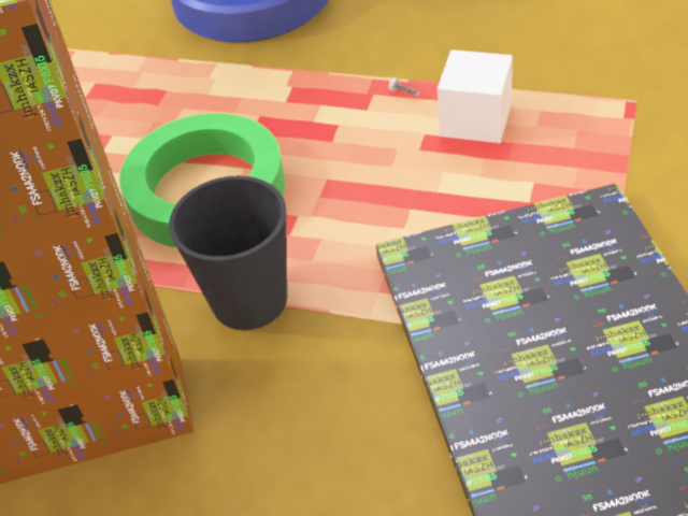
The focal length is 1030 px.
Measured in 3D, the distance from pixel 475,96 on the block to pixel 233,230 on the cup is 19.2 cm.
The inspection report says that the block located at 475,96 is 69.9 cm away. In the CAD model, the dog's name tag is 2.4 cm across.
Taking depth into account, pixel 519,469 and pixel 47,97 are 30 cm apart.
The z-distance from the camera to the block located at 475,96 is 69.9 cm.
